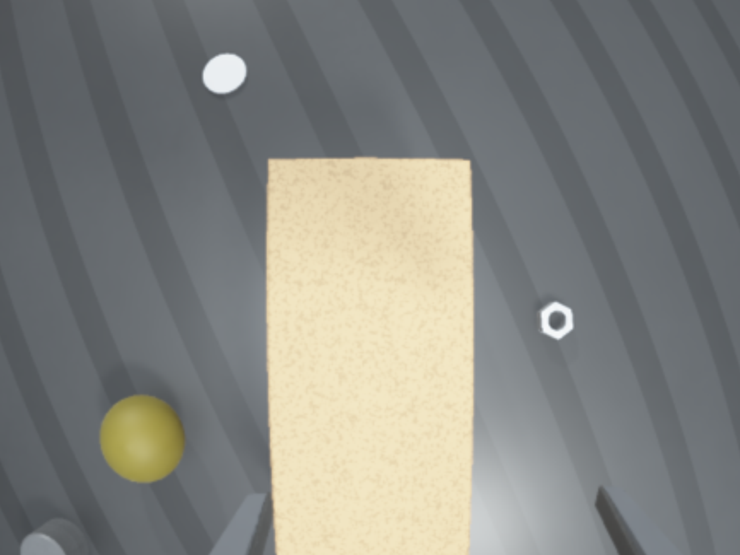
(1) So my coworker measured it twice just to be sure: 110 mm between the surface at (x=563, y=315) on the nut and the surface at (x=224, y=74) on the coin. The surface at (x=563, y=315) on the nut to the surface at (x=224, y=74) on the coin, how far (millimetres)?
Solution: 110
